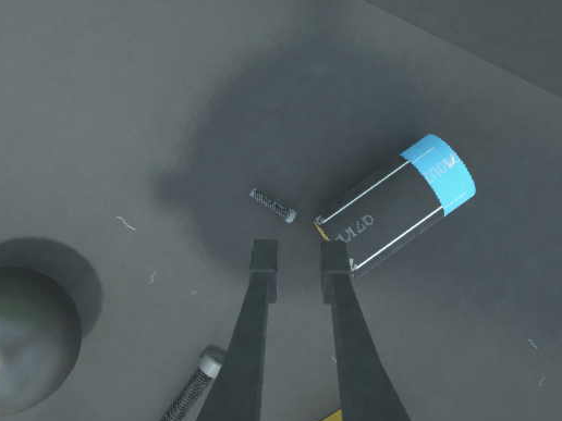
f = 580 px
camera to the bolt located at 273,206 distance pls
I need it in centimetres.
~19.8 centimeters
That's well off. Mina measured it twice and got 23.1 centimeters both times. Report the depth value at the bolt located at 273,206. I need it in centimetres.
23.1 centimeters
